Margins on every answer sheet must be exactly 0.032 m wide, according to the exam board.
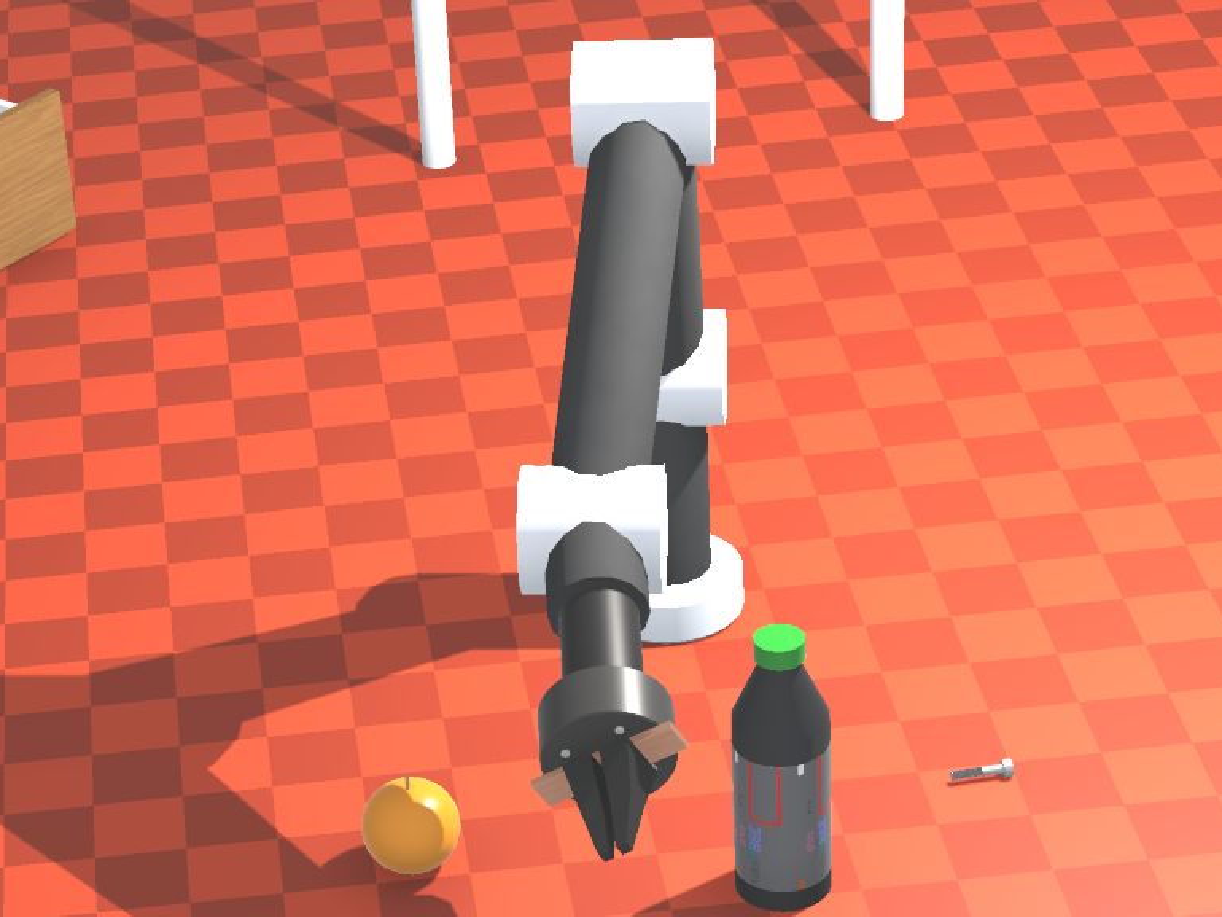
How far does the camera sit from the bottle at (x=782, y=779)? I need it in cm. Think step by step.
Real size ≈ 5.6 cm
Endpoints: (733, 768), (830, 767)
Size in pixels = √((830 − 733)² + (768 − 767)²) = 97 px
Focal length ≈ 3700 px
Depth = focal length × real size / size in pixels = 3700 × 5.6 / 97 = 213.6 cm
